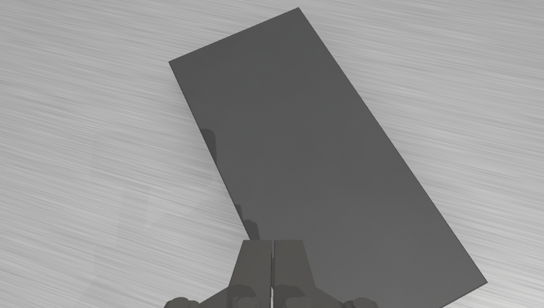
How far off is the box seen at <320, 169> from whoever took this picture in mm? 232
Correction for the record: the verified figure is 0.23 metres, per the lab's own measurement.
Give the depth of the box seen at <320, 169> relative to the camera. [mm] 230
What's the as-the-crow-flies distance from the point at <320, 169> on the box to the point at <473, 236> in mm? 95
